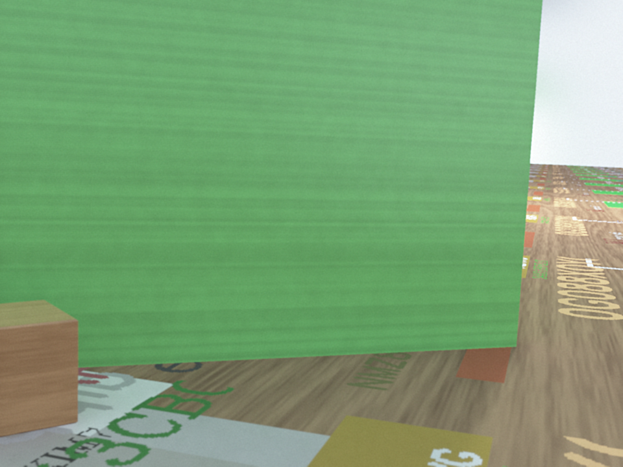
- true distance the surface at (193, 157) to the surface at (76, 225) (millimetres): 44
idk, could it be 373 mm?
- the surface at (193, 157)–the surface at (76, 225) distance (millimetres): 44
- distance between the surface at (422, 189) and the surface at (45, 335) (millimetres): 147
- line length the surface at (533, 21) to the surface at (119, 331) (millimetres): 191
